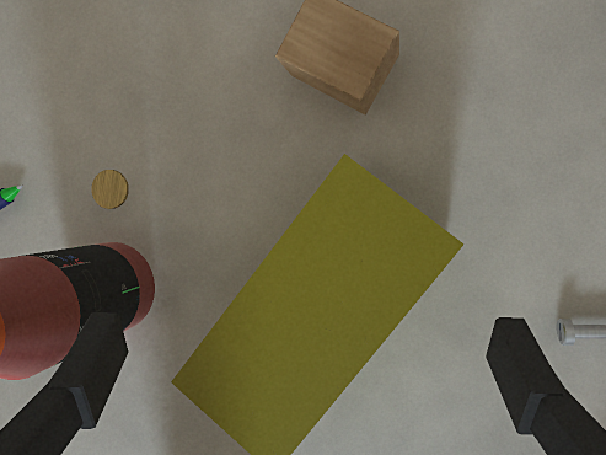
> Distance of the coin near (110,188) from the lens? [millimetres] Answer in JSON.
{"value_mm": 251}
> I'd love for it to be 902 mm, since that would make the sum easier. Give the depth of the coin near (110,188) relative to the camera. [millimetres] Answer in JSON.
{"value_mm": 251}
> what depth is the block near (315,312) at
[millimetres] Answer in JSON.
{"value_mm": 175}
